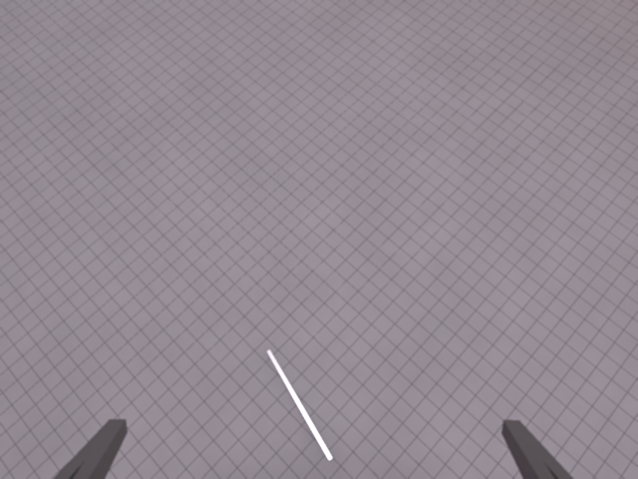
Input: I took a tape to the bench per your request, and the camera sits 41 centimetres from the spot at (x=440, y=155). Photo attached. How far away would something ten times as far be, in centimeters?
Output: 410 centimetres.
